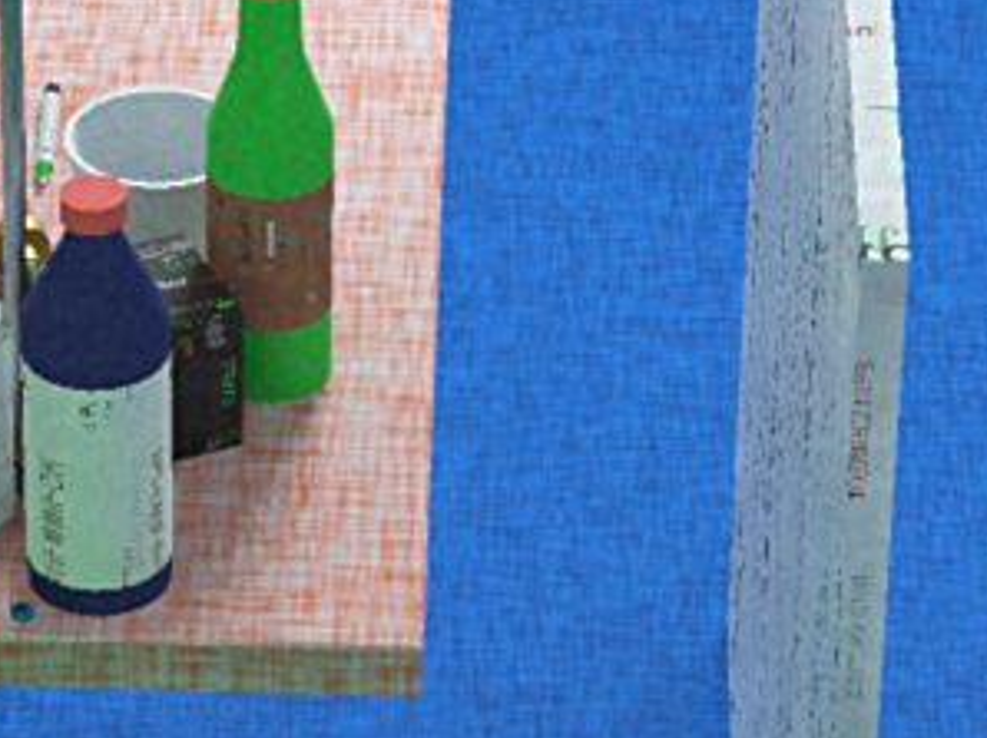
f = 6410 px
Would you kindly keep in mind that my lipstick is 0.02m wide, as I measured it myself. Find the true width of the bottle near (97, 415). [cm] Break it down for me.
Distance from the camera ≈ 284.4 cm
Opposite edges: (26, 395), (171, 392)
Apparent span = √((171 - 26)² + (395 - 392)²) = 145 px
Actual span = distance from the camera · apparent span / focal length = 284.4 · 145 / 6410 = 6.4 cm
